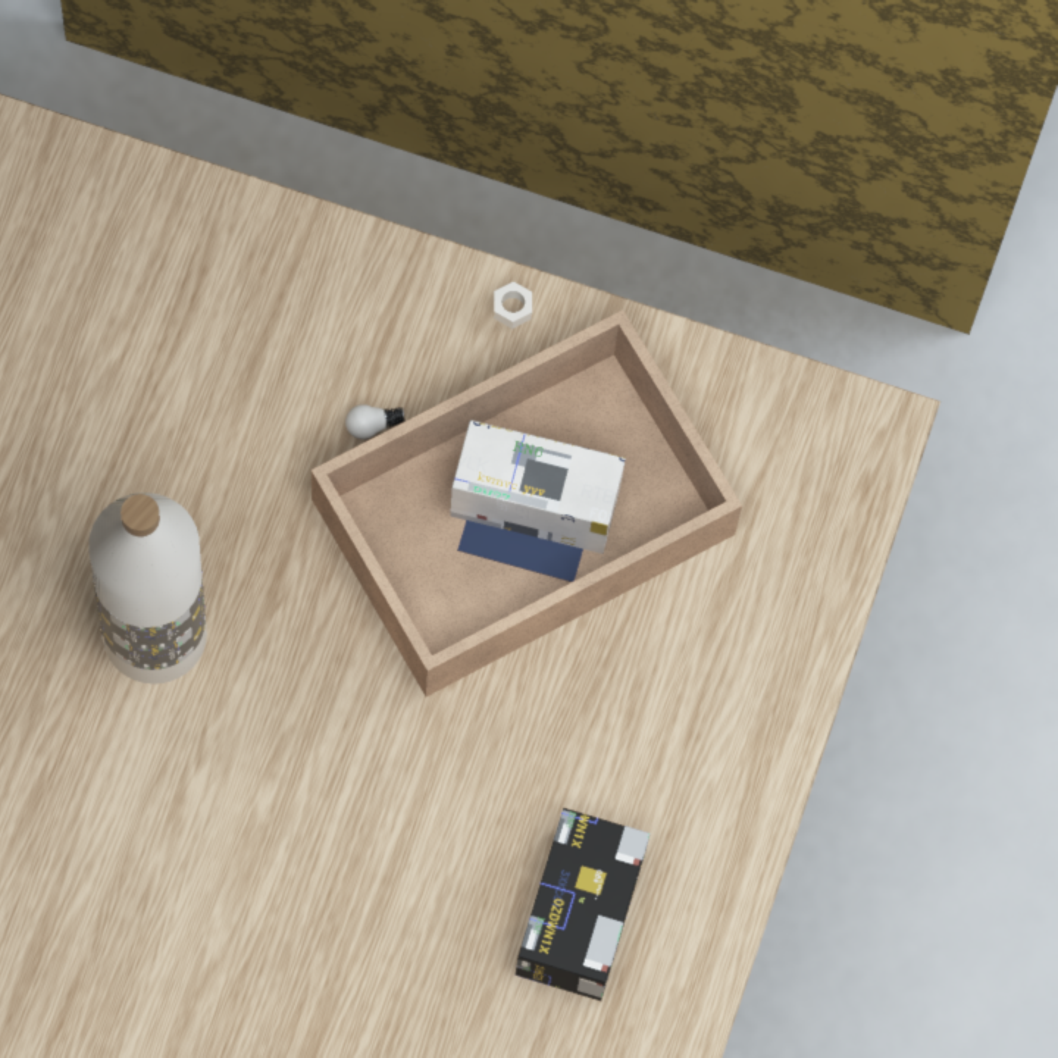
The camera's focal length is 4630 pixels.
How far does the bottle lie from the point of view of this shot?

3.66 m

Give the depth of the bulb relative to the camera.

3.94 m

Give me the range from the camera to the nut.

3.99 m

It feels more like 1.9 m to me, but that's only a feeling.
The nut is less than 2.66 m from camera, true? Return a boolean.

false

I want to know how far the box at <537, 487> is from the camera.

3.86 m

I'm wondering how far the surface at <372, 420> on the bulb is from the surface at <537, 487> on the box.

0.17 m

